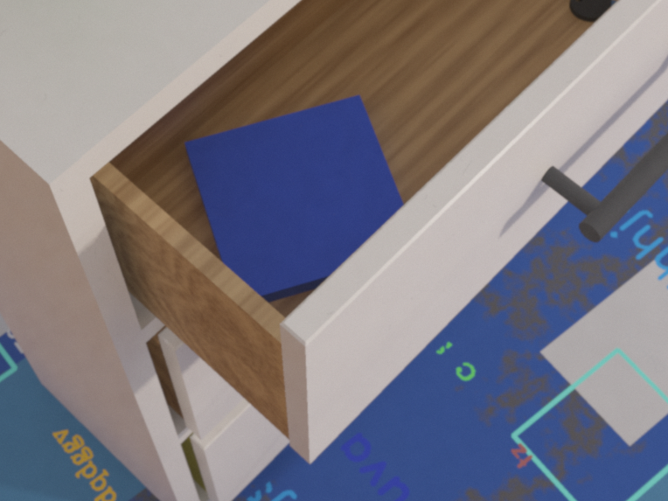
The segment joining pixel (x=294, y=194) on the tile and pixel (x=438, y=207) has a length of 15.4cm.
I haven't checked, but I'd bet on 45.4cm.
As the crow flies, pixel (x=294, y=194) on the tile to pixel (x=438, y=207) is 15.4cm.
